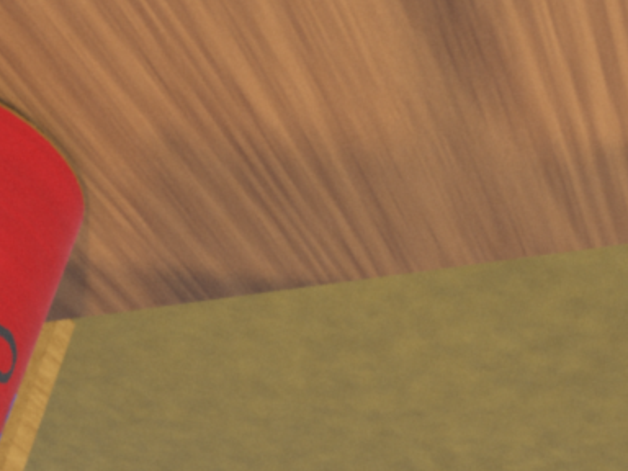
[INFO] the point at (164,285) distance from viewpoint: 29.2 centimetres
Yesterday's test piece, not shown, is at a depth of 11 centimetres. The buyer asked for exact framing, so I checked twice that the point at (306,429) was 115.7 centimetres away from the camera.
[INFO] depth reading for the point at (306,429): 115.7 centimetres
